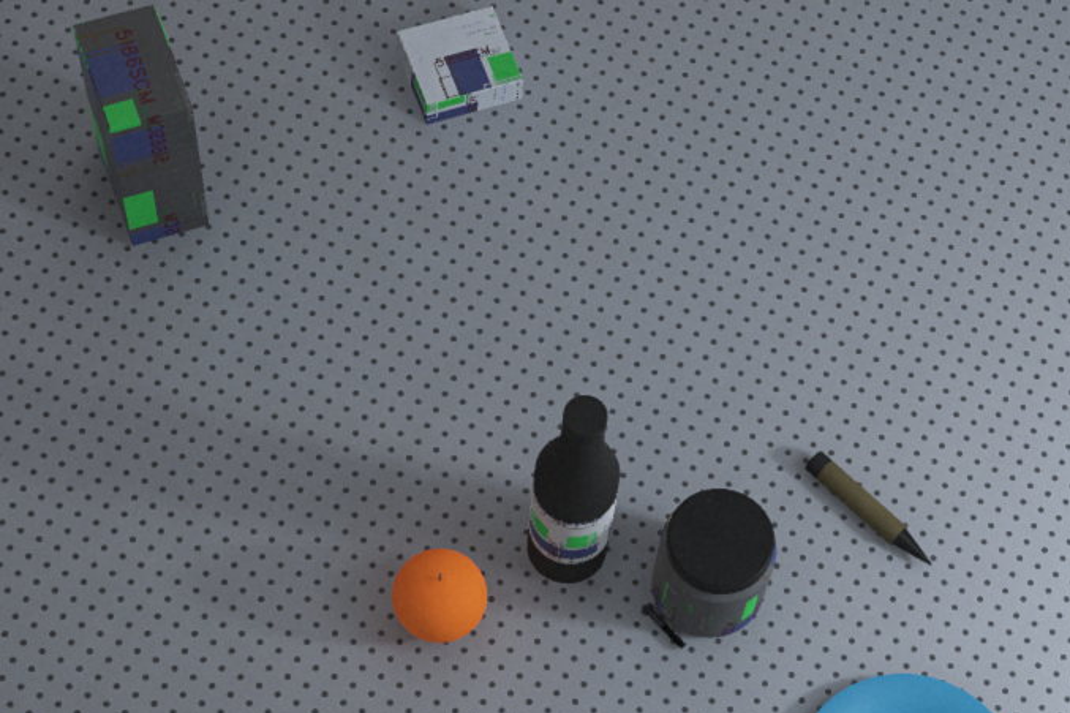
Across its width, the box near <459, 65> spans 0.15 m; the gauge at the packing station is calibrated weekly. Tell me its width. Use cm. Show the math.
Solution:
True size = 15.0 cm (from the question)
No estimate is needed, so the answer is 15.0 cm.
